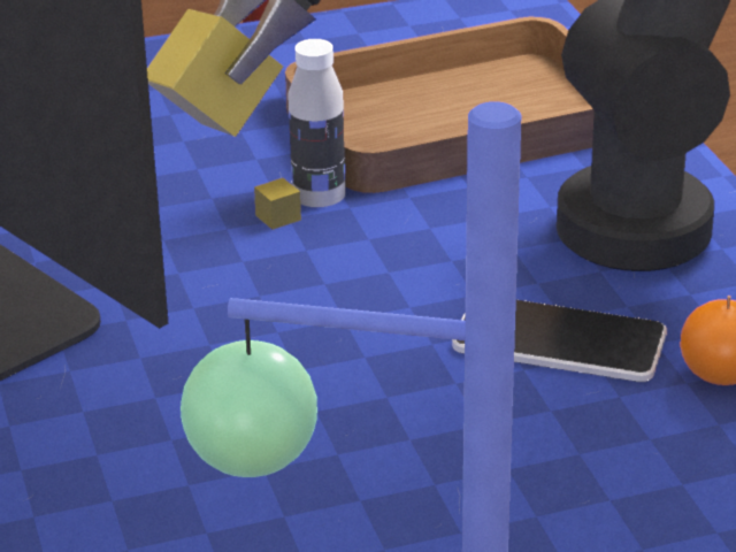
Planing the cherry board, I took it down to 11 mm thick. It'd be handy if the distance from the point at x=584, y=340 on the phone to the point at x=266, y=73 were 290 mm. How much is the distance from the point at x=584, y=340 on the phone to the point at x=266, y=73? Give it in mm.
308
